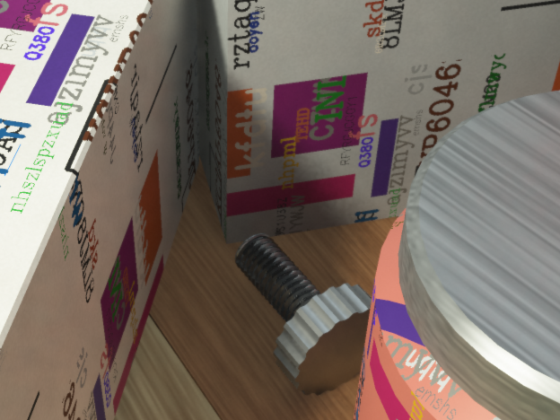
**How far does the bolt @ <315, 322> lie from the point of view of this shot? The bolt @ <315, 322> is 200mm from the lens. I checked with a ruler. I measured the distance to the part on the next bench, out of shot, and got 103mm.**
200mm

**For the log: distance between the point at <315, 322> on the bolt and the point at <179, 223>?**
55mm

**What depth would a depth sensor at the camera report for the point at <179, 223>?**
244mm

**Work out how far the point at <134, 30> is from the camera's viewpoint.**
182mm

